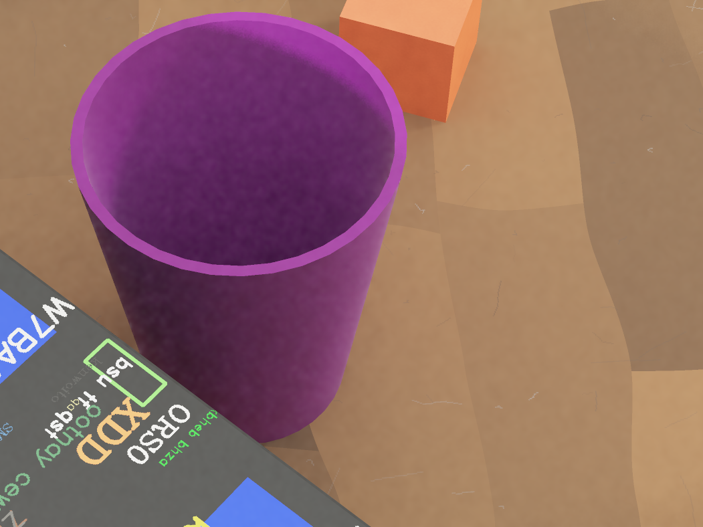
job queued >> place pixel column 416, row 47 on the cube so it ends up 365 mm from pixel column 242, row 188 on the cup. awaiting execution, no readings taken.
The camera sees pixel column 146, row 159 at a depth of 490 mm.
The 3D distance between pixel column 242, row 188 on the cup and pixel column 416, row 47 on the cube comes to 83 mm.
